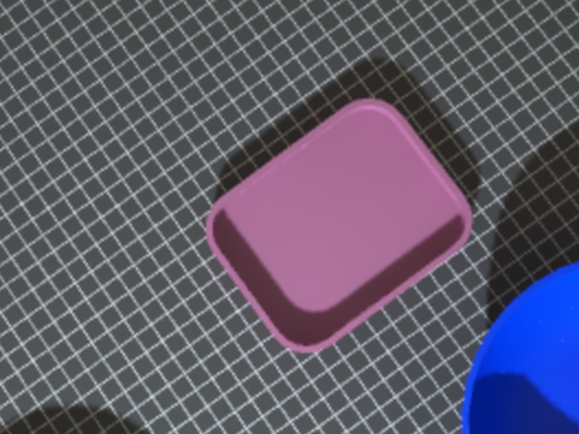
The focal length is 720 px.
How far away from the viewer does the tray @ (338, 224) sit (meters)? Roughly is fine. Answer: 0.35 m
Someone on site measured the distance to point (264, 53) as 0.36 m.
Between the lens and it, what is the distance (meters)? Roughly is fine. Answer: 0.36 m
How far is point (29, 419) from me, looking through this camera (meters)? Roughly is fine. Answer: 0.35 m
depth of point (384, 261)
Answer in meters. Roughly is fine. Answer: 0.35 m
